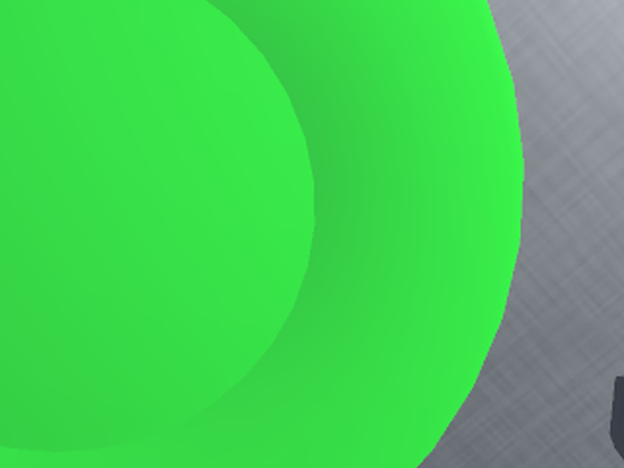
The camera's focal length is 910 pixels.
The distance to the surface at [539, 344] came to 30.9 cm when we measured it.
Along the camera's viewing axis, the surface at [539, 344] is 30.9 cm out.
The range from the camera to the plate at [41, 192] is 26.3 cm.
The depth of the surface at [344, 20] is 25.3 cm.
